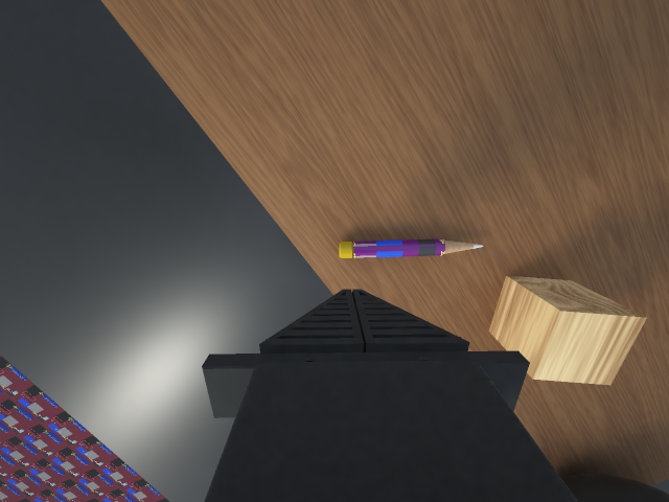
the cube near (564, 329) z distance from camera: 12.4 centimetres
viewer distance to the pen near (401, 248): 14.6 centimetres
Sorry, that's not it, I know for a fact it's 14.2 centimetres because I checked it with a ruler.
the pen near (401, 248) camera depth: 14.2 centimetres
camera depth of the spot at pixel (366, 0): 11.5 centimetres
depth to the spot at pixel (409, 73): 12.4 centimetres
